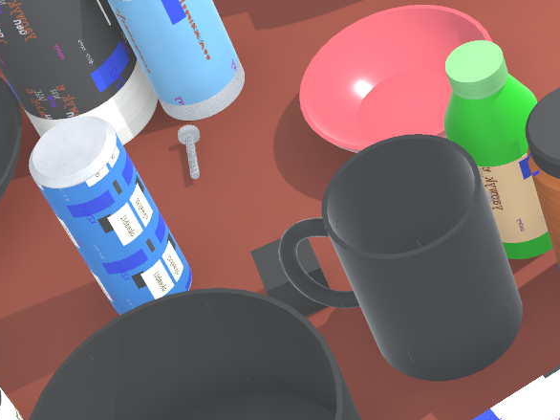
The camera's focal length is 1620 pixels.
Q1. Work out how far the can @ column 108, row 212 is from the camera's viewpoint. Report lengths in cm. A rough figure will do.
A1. 91 centimeters

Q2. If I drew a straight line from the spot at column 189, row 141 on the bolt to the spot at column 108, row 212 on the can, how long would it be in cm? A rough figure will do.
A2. 16 centimeters

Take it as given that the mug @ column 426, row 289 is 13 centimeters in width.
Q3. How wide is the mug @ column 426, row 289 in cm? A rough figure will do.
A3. 13 centimeters

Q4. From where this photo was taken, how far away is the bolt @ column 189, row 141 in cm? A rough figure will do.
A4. 103 centimeters

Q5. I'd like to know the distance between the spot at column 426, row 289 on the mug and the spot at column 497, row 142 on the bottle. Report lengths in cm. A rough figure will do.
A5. 9 centimeters

